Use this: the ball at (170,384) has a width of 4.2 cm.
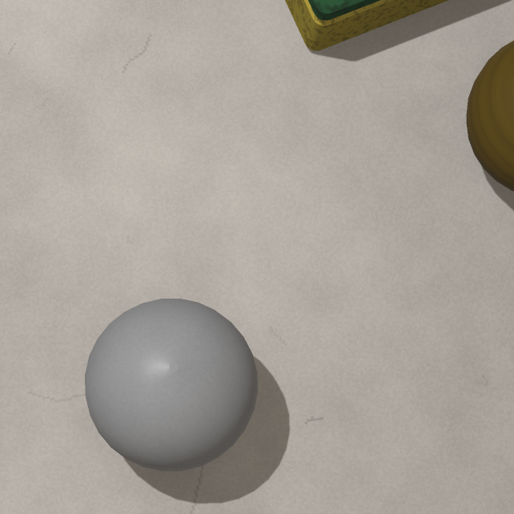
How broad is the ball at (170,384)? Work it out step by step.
Physical size = 4.2 cm (given)
Answer: 4.2 cm
